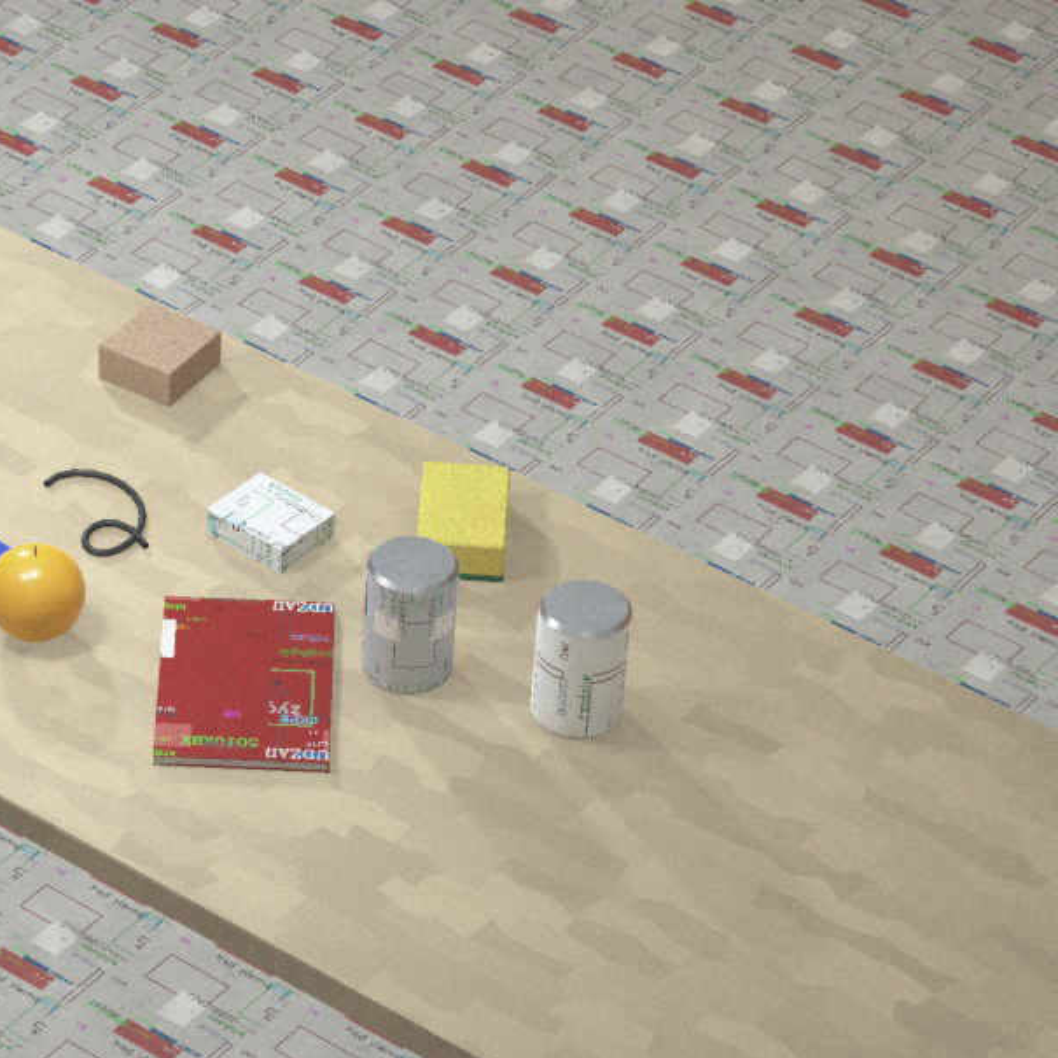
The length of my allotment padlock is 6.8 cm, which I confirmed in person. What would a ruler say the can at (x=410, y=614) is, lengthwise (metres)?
0.13 m
